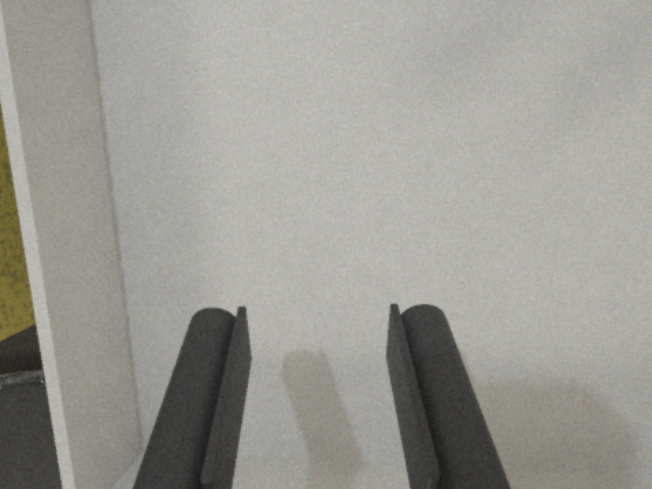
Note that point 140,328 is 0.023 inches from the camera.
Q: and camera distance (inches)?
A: That 0.023 inches doesn't fit this picture. I'd estimate 7 inches.
